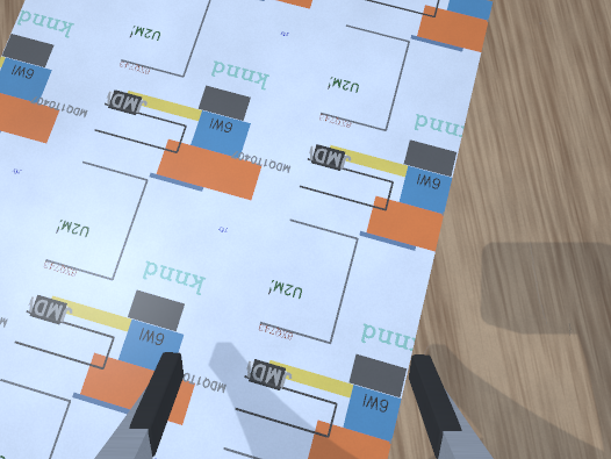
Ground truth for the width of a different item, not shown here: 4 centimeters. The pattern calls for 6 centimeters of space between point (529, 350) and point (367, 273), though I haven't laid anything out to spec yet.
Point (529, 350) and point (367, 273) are 7 centimeters apart.
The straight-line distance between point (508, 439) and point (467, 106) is 14 centimeters.
